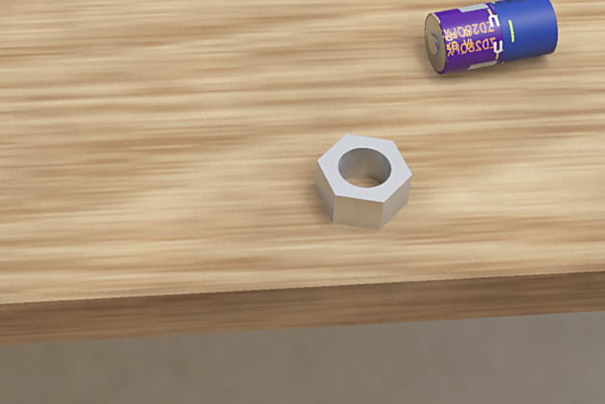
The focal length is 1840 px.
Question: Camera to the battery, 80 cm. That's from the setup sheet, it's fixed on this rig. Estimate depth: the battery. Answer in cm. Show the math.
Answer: Distance ≈ 80.0 cm (given)
Answer: 80.0 cm
